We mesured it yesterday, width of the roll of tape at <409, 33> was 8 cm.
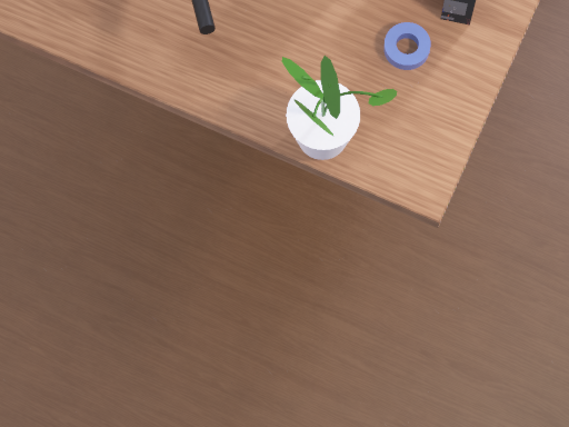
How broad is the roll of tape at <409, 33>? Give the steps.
Actual size = 8.0 cm (from the question)
Answer: 8.0 cm
